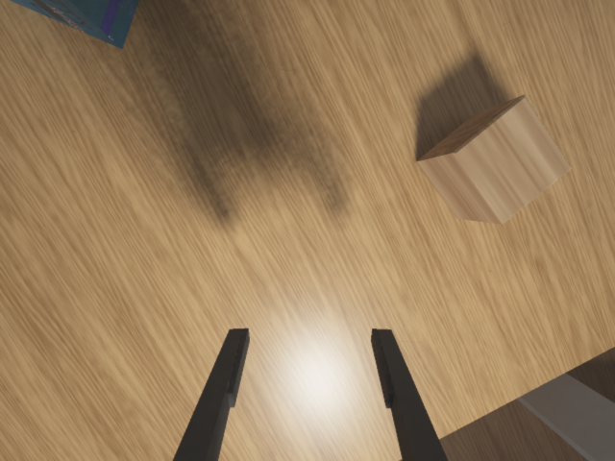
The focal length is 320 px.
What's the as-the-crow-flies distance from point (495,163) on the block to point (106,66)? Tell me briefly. Close to 25 cm.
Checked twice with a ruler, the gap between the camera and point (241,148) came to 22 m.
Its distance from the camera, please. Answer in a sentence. It looks closer to 22.3 cm, so I'd double-check that 22 m.
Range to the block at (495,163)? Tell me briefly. Somewhere near 18.4 cm.
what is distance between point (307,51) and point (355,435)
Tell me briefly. roughly 28.8 cm
